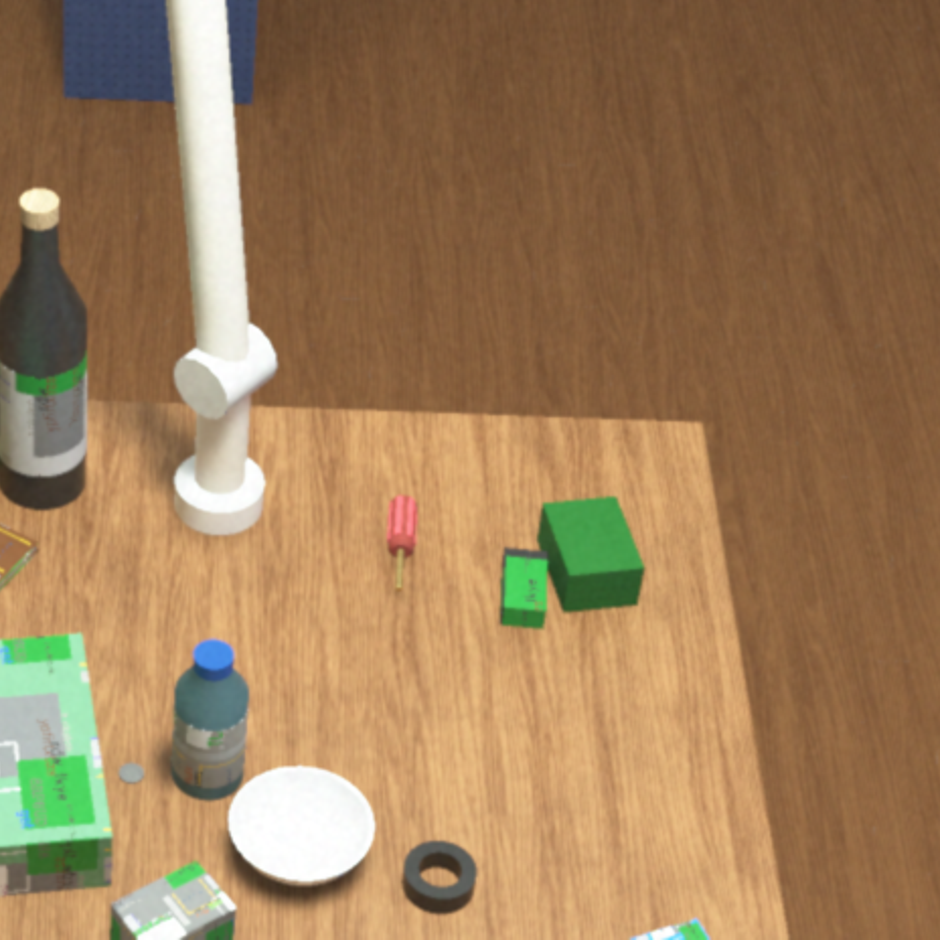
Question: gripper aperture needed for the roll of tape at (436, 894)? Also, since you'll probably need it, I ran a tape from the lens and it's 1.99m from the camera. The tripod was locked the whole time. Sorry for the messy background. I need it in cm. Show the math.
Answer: Distance ≈ 199.0 cm (your figure)
Endpoints: (404, 872), (475, 882)
Apparent size = √((475 − 404)² + (882 − 872)²) = 72 px
Focal length ≈ 2770 px
True size = distance × apparent size ÷ focal length = 199.0 × 72 ÷ 2770 = 5.2 cm
